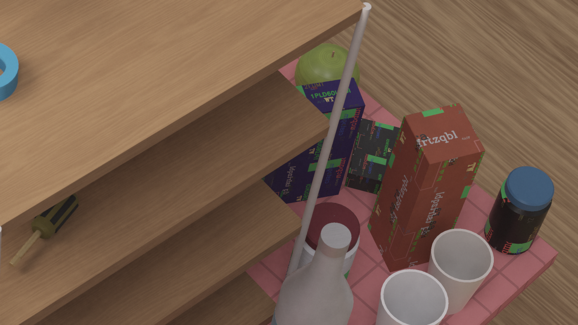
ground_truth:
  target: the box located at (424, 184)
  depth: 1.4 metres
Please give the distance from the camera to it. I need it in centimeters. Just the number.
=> 140
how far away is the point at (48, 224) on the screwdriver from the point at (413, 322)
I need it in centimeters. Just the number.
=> 42
